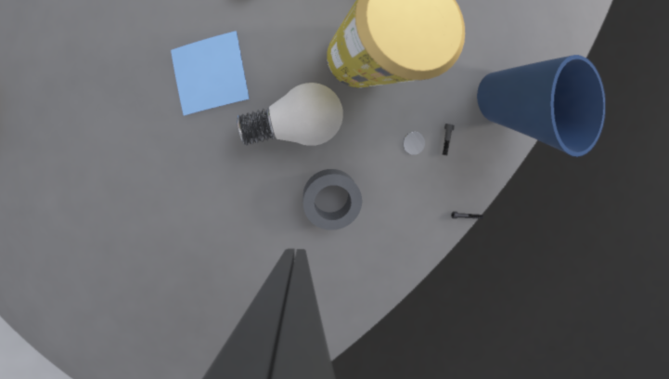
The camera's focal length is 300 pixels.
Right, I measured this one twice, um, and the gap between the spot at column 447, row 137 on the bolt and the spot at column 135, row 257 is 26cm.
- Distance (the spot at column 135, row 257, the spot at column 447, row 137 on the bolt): 26cm.
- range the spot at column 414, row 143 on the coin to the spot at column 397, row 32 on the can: 12.3cm.
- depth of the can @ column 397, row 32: 8.4cm.
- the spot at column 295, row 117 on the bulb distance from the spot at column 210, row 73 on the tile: 7cm.
